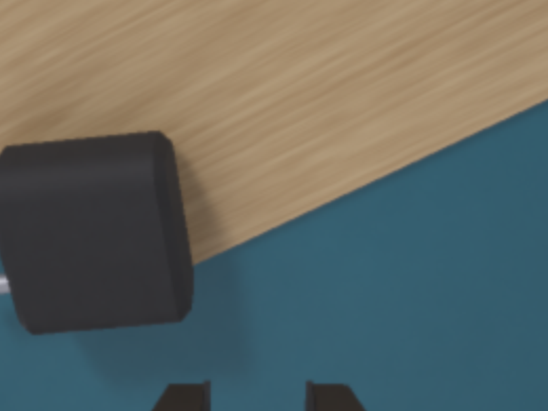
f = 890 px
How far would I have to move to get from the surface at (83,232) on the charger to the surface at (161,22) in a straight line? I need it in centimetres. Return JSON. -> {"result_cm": 4.3}
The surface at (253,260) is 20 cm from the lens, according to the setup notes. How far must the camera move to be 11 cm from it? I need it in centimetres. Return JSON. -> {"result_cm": 9}
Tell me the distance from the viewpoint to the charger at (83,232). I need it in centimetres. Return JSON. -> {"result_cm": 17.1}
